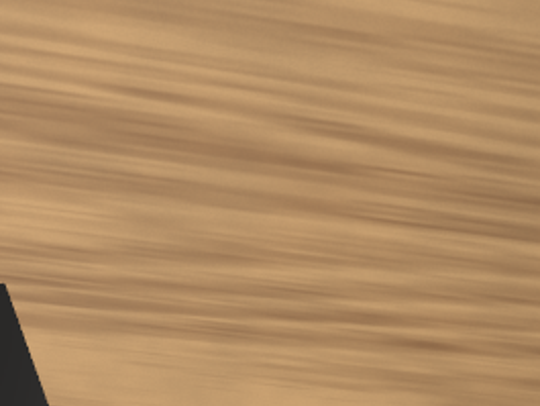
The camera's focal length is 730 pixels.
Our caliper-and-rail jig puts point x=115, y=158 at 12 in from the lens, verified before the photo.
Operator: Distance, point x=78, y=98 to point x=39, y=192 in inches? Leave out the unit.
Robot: 2.1
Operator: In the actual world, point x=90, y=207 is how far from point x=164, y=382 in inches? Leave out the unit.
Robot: 4.8
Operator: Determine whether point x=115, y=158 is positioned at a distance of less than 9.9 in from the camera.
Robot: nope
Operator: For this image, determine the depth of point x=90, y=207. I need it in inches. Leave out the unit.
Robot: 12.7
